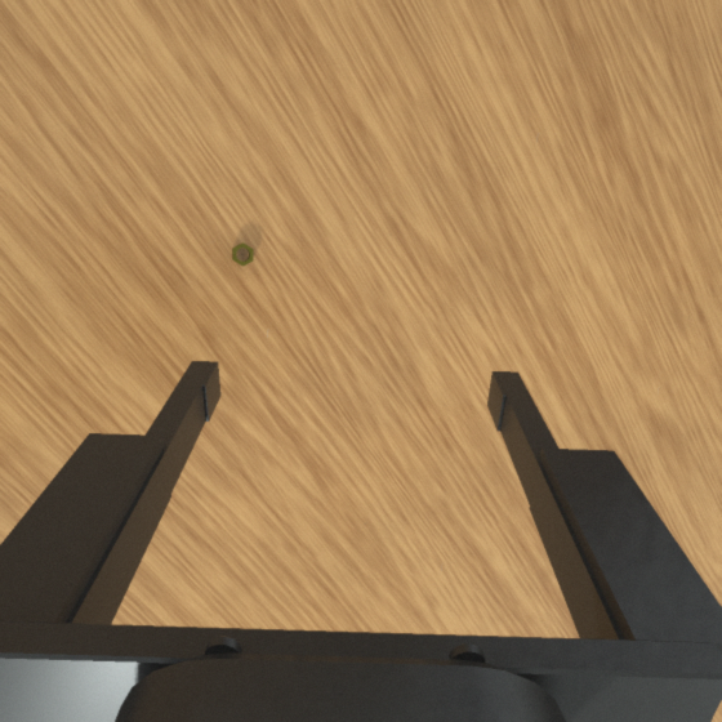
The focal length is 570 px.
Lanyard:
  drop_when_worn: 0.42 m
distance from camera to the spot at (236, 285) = 0.28 m
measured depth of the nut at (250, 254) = 0.27 m
